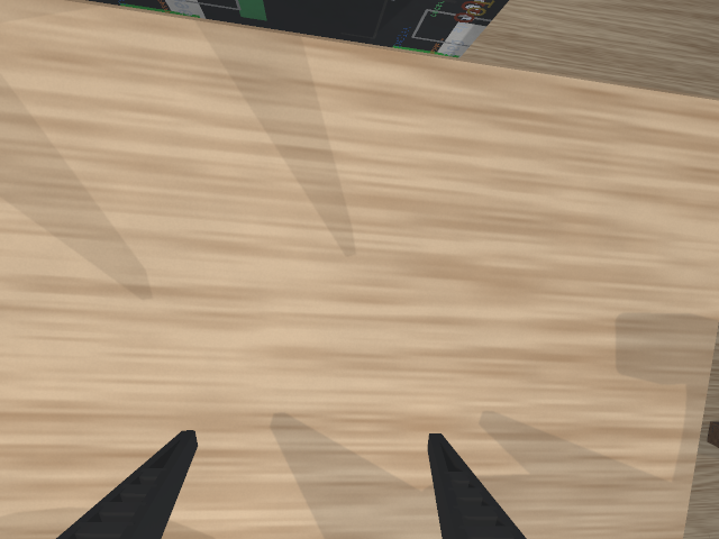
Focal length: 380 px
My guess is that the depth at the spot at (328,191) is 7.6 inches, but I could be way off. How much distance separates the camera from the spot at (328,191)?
The spot at (328,191) sits about 5.7 inches away.
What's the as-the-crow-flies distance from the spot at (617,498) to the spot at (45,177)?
About 10.6 inches, straight-line.
